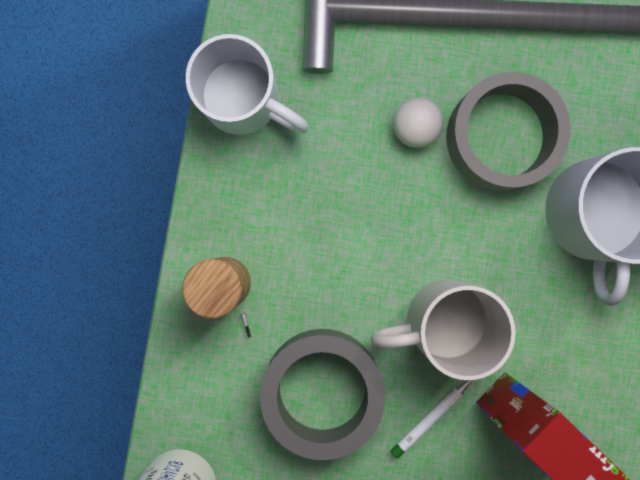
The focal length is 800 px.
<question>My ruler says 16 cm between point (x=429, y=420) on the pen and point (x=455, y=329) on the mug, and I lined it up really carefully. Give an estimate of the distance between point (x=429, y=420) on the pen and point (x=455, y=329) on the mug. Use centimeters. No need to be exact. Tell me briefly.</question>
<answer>Using the given value, 16 cm.</answer>
